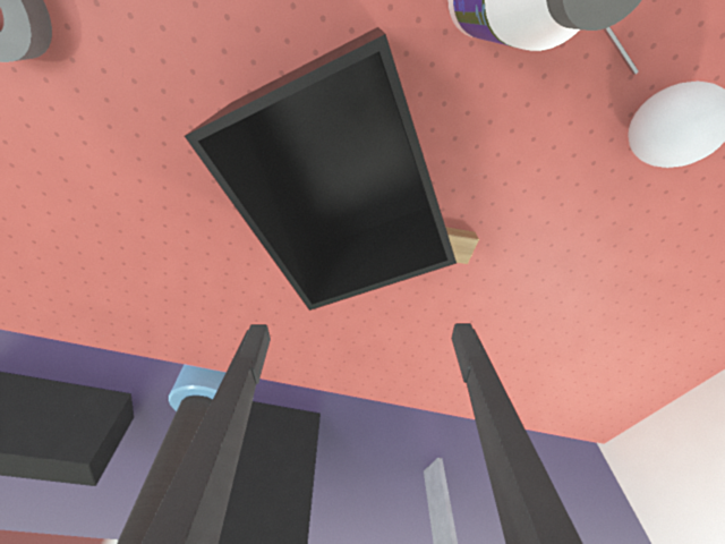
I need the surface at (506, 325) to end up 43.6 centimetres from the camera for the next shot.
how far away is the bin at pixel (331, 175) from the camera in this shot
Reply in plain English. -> The camera is separated from the bin at pixel (331, 175) by 29.2 centimetres.
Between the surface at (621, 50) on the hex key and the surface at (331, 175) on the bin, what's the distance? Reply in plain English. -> The distance from the surface at (621, 50) on the hex key to the surface at (331, 175) on the bin is 22.7 centimetres.
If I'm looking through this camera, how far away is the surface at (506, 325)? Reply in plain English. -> Measured from the camera, the surface at (506, 325) is 41.2 centimetres away.
